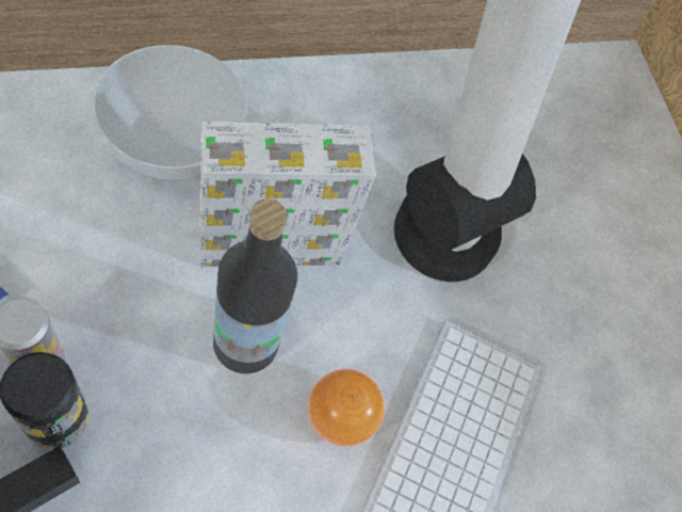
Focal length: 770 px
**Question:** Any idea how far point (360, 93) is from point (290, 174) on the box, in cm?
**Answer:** ~36.8 centimetres.

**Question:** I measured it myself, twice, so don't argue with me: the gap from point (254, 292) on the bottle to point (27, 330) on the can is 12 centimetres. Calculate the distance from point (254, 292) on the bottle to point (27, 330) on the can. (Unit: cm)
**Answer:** 12 centimetres.

